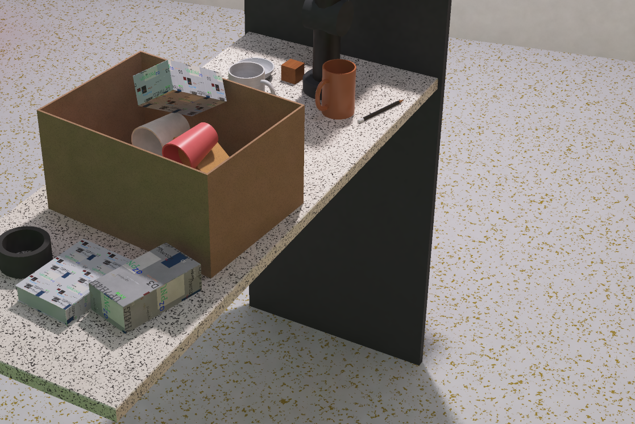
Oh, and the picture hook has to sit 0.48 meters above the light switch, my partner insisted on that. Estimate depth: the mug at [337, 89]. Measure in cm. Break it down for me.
Actual size: about 13.2 cm
Edge pixels: (334, 119), (336, 59)
Size in the image = sqrt((336 - 334)^2 + (119 - 59)^2) = 60 px
Focal length: about 1260 px
Distance = focal length * actual size / size in the image = 1260 * 13.2 / 60 = 277.2 cm
